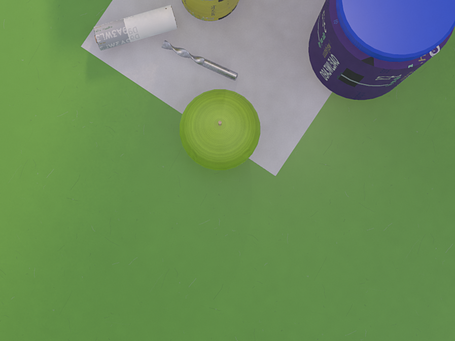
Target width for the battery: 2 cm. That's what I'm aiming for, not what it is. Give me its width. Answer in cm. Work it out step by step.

Distance: about 61.9 cm
Edge pixels: (131, 16), (138, 39)
Span in the image = sqrt((138 - 131)^2 + (39 - 16)^2) = 24 px
Focal length: about 720 px
Actual span = distance * span in the image / focal length = 61.9 * 24 / 720 = 2.1 cm
